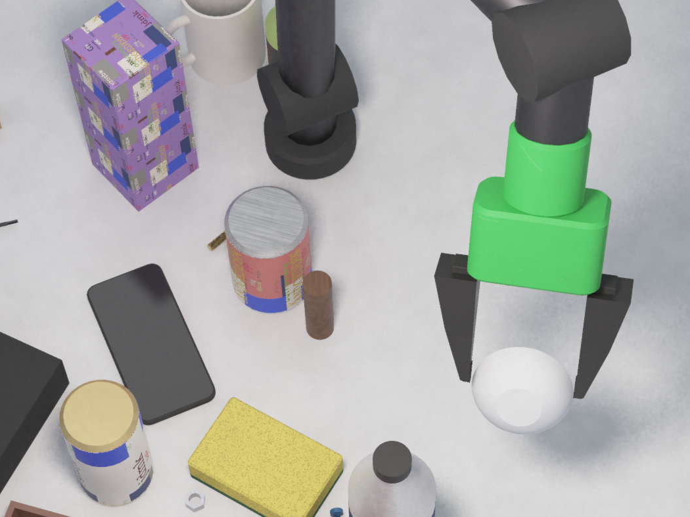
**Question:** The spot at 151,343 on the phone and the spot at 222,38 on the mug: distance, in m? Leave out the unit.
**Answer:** 0.3

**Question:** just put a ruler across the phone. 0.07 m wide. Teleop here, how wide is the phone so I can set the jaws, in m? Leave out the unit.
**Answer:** 0.07

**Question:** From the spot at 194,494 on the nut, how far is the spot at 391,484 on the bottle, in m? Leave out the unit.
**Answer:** 0.24

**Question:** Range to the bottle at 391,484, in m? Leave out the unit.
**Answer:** 1.4

